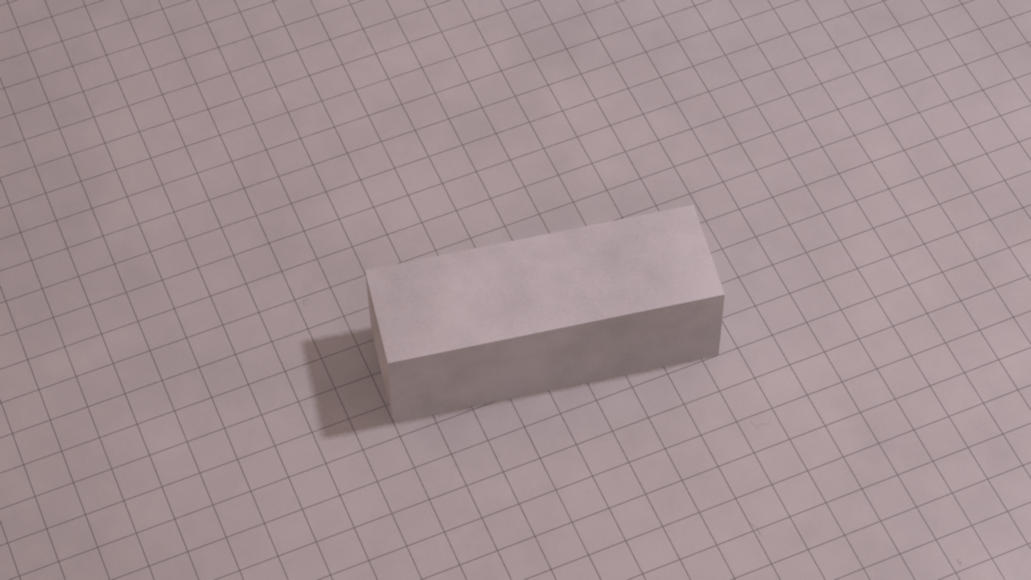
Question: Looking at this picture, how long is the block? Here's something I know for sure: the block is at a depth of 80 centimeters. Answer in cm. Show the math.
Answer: Distance ≈ 80.0 cm (as stated)
Endpoints: (375, 347), (718, 276)
Size in the image = √((718 - 375)² + (347 - 276)²) = 350 px
Focal length ≈ 2470 px
Physical size = distance × size in the image / focal length = 80.0 × 350 / 2470 = 11.3 cm
